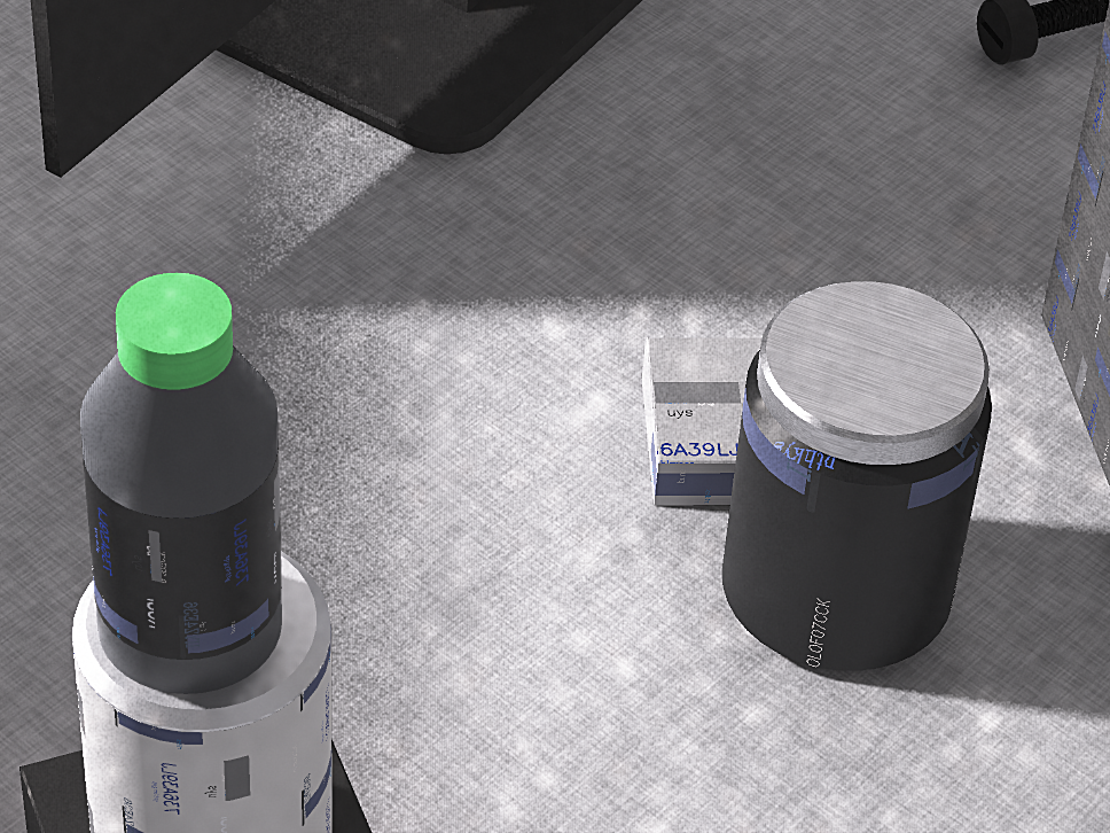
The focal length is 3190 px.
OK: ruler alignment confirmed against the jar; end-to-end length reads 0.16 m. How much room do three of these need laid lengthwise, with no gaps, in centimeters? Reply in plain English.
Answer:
It works out to 48 centimetres.
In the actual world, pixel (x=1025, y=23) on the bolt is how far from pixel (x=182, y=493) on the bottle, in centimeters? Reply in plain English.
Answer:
Straight line: 78 centimetres.
